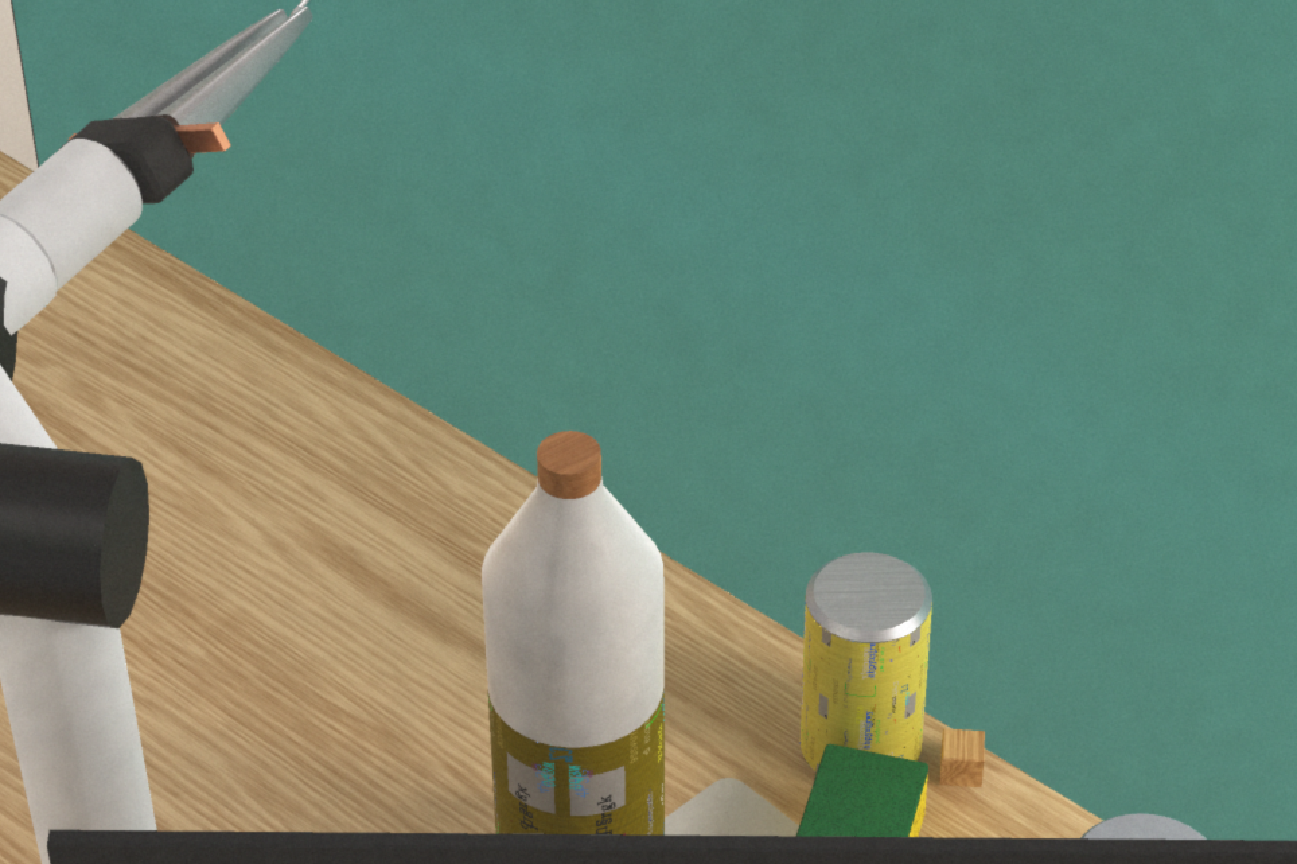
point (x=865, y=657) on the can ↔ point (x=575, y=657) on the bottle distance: 0.21 meters
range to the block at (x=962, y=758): 1.87 meters
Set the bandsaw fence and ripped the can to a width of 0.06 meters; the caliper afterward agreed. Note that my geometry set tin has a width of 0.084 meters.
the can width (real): 0.06 meters
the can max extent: 0.1 meters
